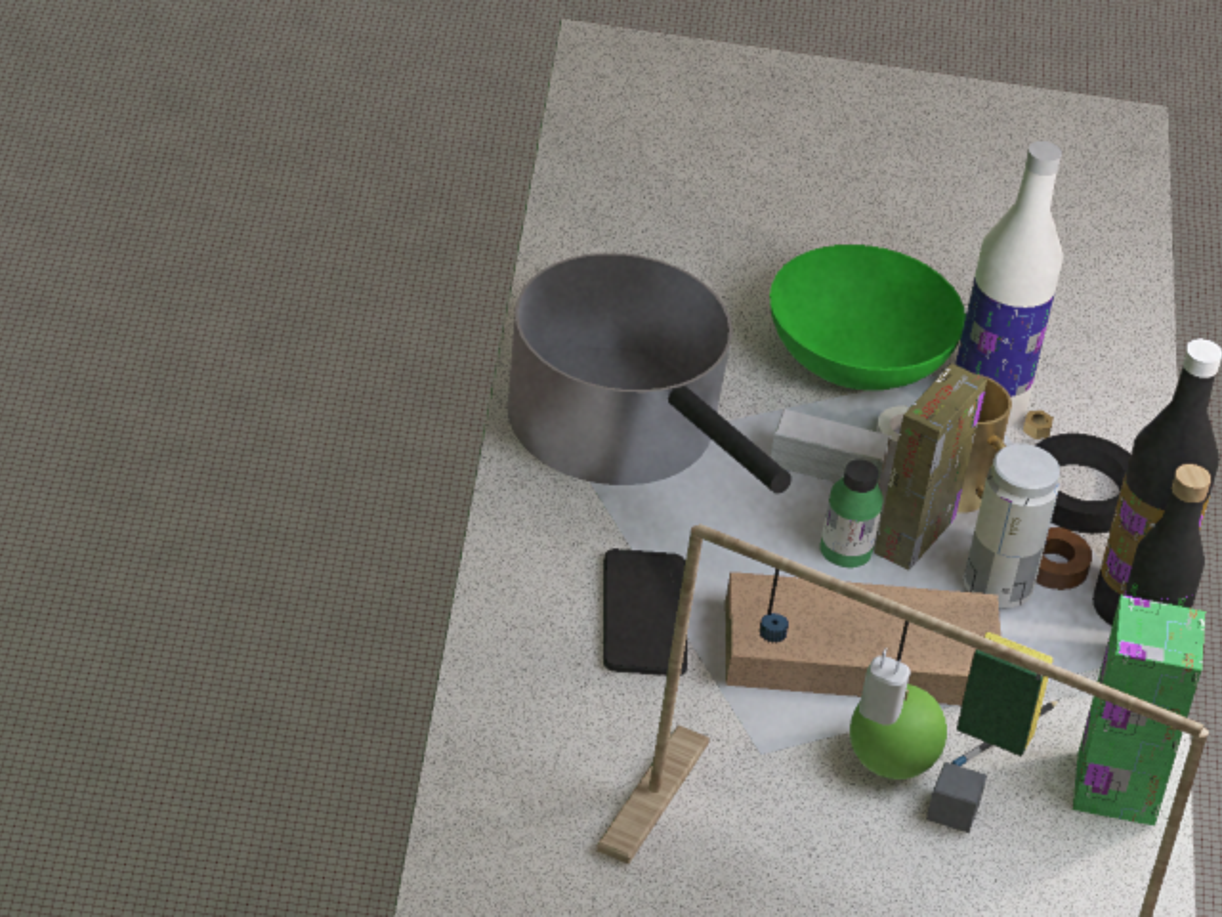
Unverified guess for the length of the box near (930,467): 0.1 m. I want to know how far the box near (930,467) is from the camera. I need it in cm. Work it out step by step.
Actual size ≈ 19.1 cm
Endpoints: (906, 567), (952, 364)
Size in the image = √((952 - 906)² + (567 - 364)²) = 208 px
Focal length ≈ 3690 px
Distance from the camera = focal length × actual size / size in the image = 3690 × 19.1 / 208 = 338.8 cm
